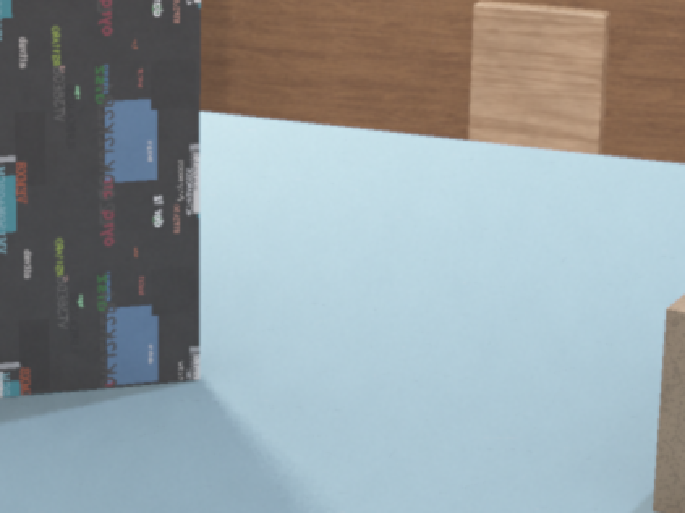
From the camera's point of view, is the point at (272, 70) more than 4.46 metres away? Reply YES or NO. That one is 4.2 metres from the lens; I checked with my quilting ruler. NO
